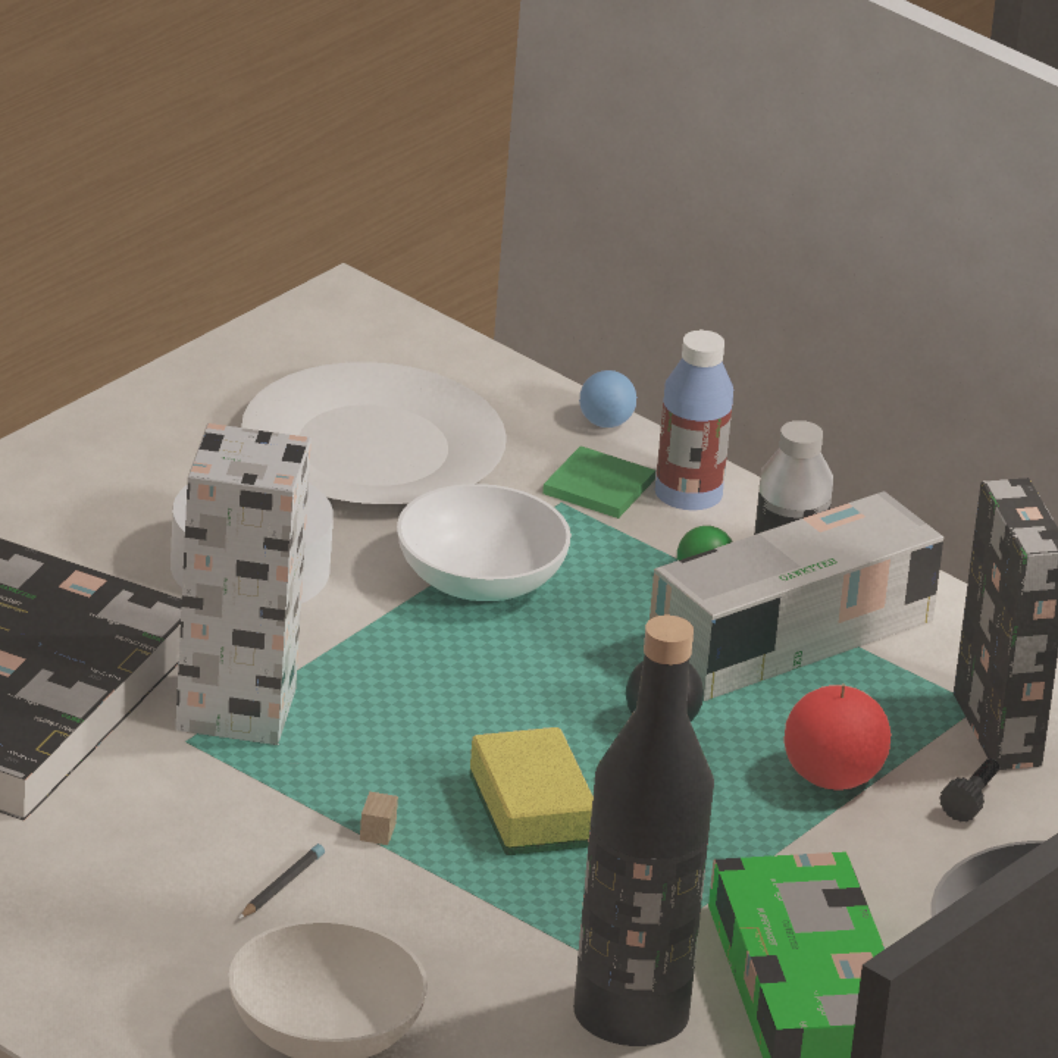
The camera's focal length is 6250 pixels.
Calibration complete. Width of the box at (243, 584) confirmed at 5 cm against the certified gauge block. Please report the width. 5 cm
